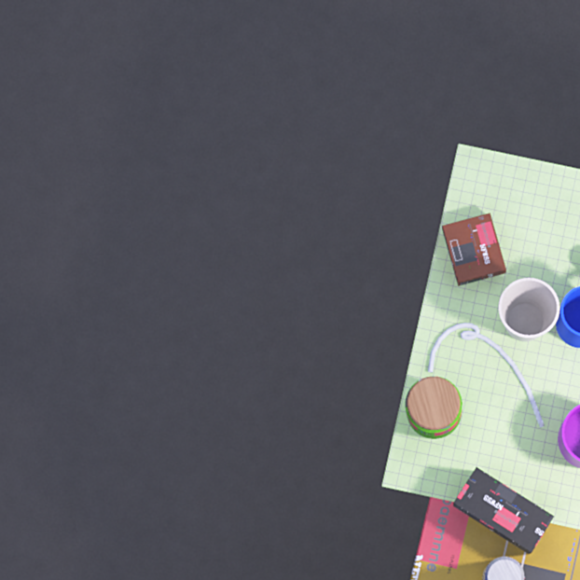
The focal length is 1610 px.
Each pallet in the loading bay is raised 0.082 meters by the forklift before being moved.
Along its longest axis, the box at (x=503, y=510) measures 0.13 meters.
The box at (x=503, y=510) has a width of 0.06 meters.
